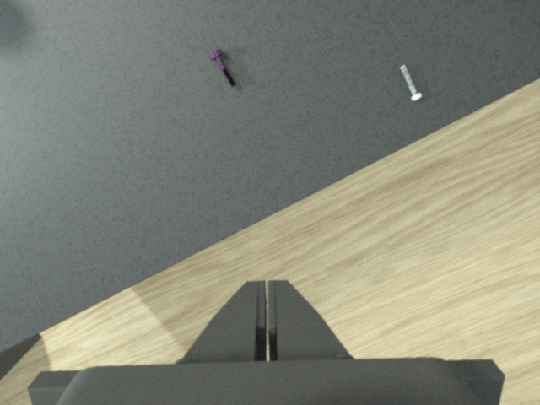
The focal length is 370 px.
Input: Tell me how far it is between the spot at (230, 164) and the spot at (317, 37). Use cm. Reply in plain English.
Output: About 16.3cm, straight-line.
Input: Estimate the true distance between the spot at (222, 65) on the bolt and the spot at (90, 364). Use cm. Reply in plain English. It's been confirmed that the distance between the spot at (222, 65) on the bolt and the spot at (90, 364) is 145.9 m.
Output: About 145.9cm, going by the photo. Is 145.9 m a typo?
